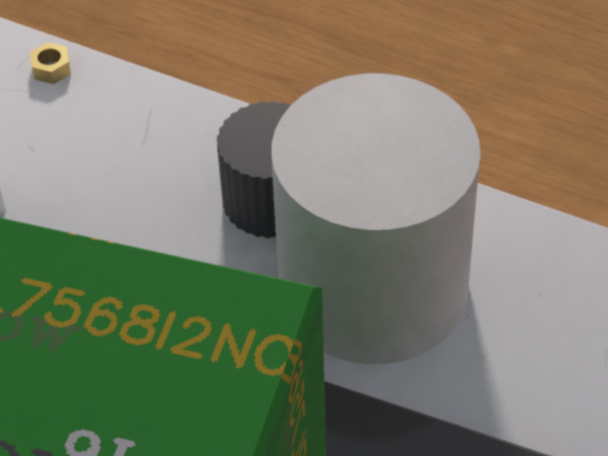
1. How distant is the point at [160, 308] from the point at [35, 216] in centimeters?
22.6 cm
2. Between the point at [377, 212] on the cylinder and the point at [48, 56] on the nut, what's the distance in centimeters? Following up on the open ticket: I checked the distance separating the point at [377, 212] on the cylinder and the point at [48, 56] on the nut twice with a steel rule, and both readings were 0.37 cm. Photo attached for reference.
That 0.37 cm doesn't fit this picture. I'd estimate 13.5 cm.
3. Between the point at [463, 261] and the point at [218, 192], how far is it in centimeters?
7.5 cm
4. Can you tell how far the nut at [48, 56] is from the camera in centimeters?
44.9 cm
